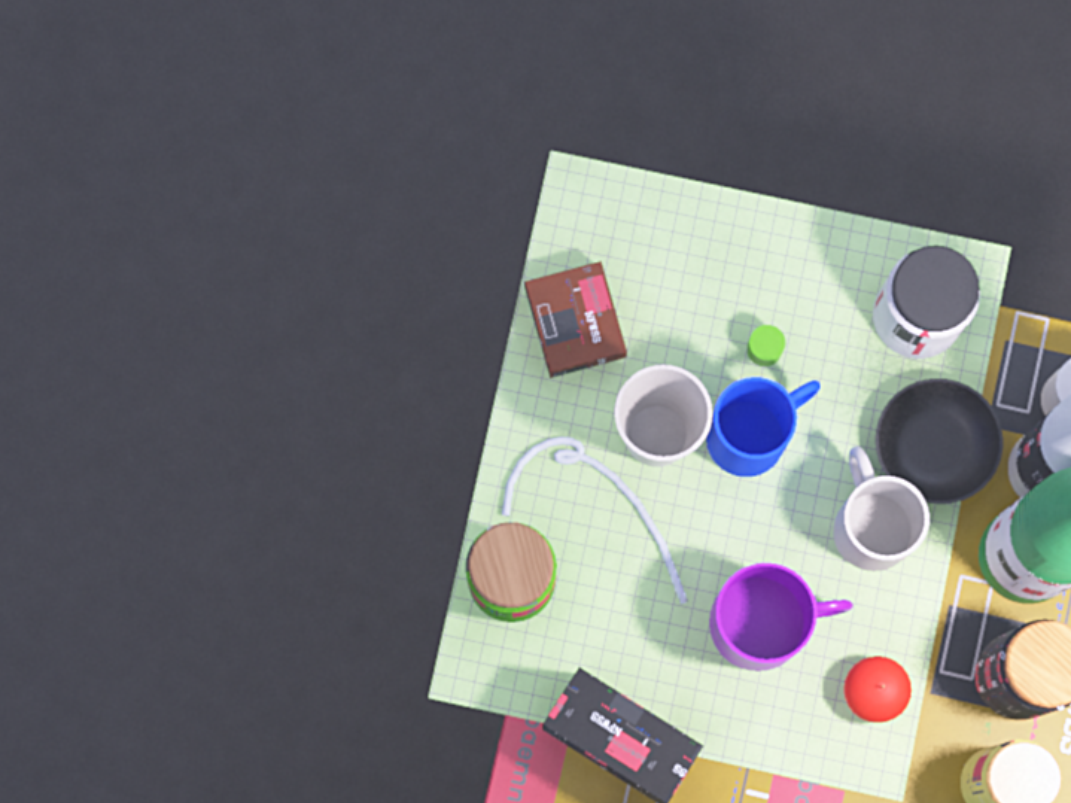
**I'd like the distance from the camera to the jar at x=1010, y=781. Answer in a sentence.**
Relative to the camera, the jar at x=1010, y=781 sits at a depth of 2.15 m.

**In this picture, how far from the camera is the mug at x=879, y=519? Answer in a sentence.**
The distance from the camera to the mug at x=879, y=519 is 2.31 m.

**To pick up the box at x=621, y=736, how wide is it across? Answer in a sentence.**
The span of the box at x=621, y=736 from edge to edge is 0.06 m.

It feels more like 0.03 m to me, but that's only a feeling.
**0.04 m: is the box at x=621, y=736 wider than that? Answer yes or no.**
yes

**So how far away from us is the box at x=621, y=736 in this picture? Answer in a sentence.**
Measured from the camera, the box at x=621, y=736 is 2.22 m away.

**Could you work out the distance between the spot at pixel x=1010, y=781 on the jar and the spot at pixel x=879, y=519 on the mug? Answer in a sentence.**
From the spot at pixel x=1010, y=781 on the jar to the spot at pixel x=879, y=519 on the mug it is 0.29 m.

